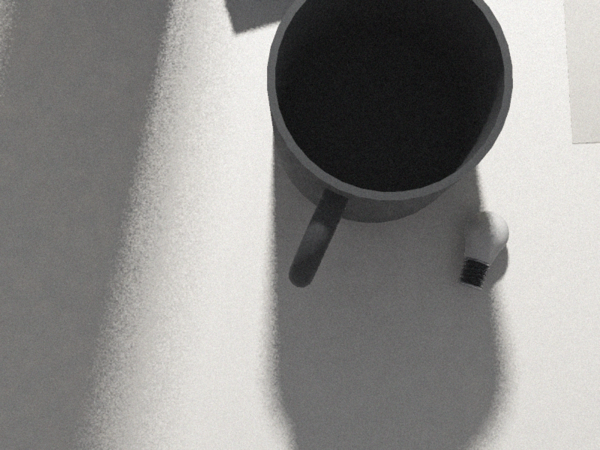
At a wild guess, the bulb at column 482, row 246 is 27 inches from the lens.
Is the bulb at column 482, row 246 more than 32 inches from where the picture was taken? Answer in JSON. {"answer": false}
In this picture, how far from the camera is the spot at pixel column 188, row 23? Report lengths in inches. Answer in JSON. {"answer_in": 21.3}
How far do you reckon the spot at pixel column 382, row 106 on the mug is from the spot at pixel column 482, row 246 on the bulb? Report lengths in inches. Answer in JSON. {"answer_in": 3}
